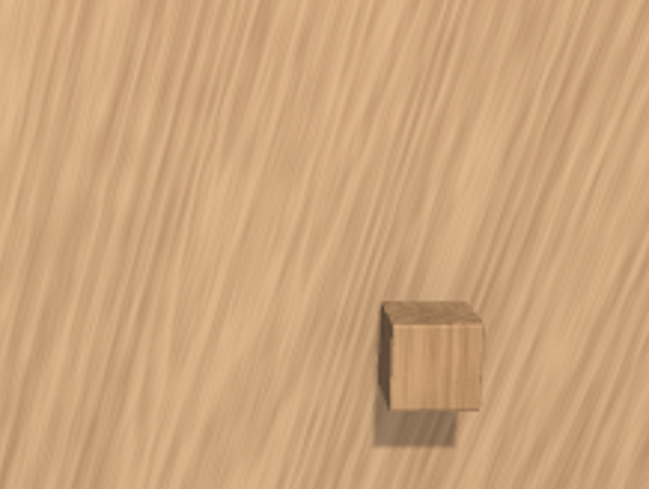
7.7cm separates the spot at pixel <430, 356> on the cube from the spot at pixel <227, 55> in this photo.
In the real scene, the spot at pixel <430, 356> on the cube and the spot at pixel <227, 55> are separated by 7.7cm, point to point.
